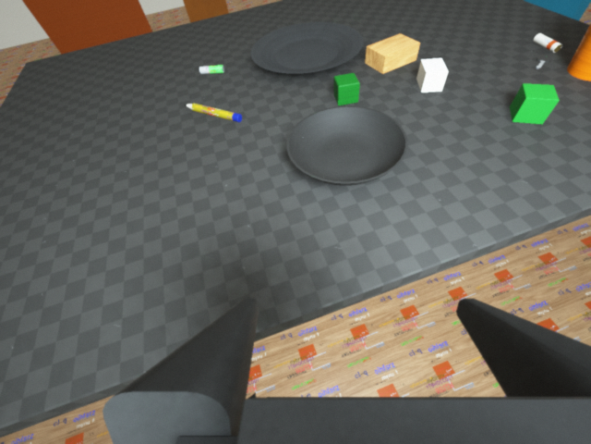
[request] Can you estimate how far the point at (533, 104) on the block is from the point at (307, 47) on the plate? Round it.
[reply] 17 inches
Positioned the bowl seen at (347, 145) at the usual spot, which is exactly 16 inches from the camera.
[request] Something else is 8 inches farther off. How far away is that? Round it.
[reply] 24 inches
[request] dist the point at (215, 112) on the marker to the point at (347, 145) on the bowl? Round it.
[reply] 9 inches
